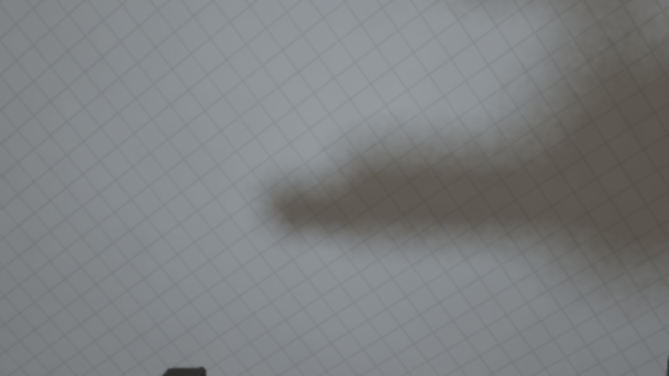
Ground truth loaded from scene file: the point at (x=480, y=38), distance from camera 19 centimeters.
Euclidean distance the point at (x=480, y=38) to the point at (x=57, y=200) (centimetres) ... 18
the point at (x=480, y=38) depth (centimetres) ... 19
